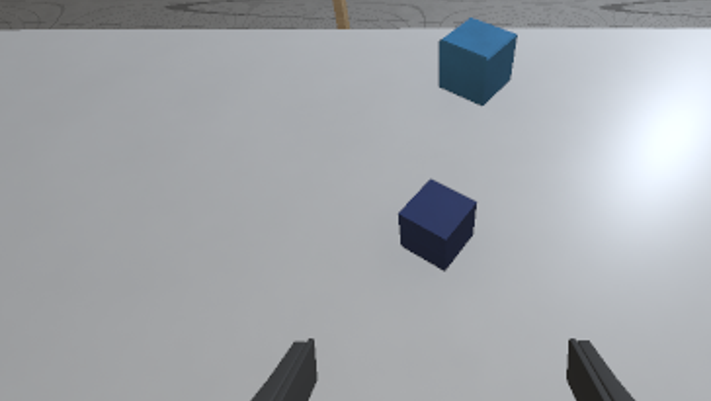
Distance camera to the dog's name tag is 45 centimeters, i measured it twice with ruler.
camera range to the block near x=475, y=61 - 33 centimeters.
